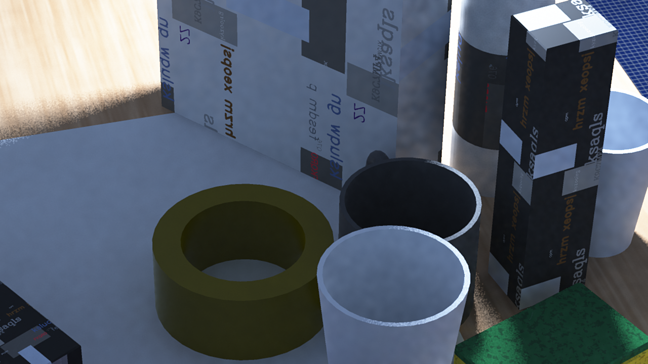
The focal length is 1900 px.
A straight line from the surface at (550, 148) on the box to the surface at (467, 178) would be 2.8 in long.
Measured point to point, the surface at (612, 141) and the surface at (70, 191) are 14.1 in apart.
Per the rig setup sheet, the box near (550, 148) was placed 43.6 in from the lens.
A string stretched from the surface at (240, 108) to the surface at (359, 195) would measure 6 in.
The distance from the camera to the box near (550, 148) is 43.6 in.
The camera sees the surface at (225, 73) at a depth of 50.4 in.
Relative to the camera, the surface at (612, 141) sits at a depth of 48.3 in.
